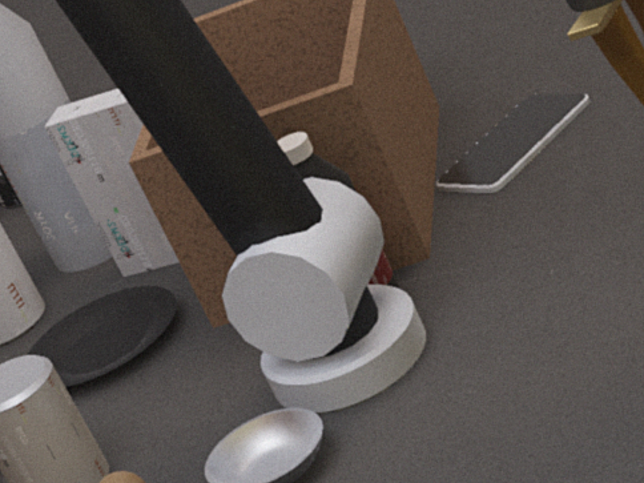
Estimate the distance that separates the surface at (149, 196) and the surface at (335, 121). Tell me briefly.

~0.17 m

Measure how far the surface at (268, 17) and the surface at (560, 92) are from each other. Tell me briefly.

Just about 0.29 m.

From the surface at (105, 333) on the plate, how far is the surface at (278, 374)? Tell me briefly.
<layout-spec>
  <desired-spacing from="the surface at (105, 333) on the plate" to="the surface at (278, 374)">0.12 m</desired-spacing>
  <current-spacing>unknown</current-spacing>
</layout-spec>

About 0.31 m.

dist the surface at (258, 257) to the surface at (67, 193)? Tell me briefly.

It comes to 0.48 m.

